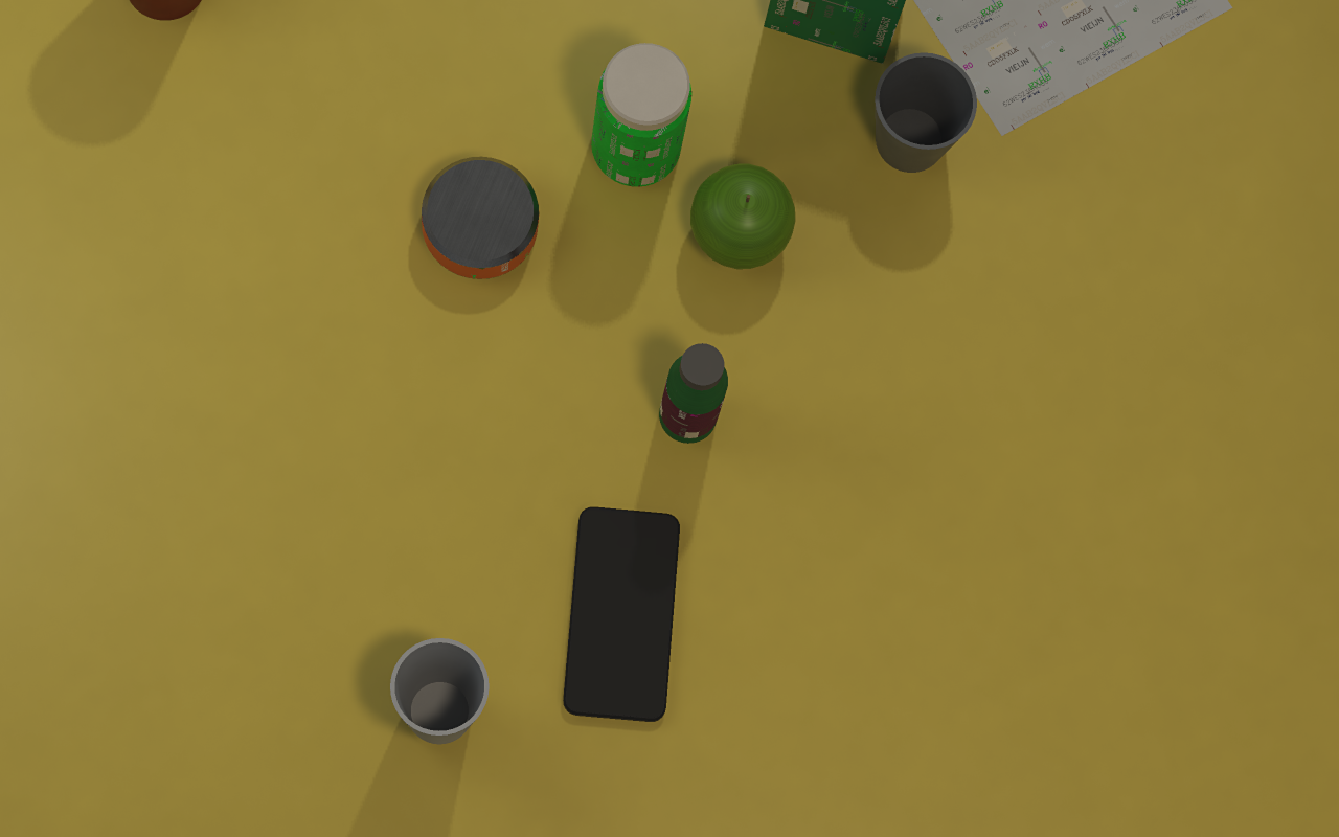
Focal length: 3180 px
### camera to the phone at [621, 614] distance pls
Looks like 2.26m.

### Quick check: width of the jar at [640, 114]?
roughly 0.06m

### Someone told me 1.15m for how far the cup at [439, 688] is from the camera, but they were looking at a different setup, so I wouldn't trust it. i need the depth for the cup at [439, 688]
The cup at [439, 688] sits about 2.24m away.

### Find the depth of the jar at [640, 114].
The jar at [640, 114] sits about 2.23m away.

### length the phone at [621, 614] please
I'd say 0.15m.

